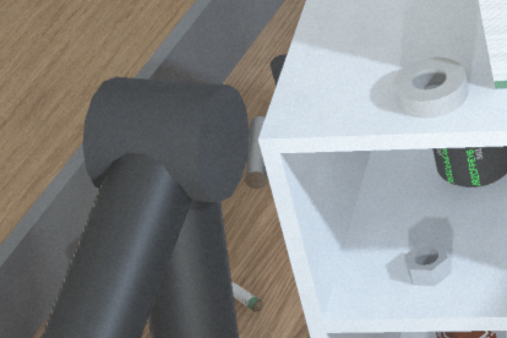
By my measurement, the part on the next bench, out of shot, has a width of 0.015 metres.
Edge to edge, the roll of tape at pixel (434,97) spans 0.06 metres.
